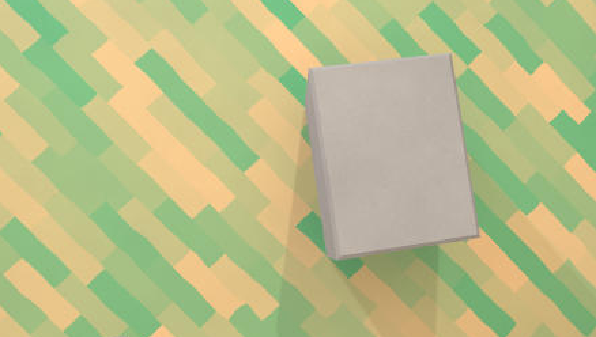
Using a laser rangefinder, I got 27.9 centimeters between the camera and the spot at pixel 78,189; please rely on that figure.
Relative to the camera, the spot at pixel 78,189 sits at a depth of 27.9 centimeters.
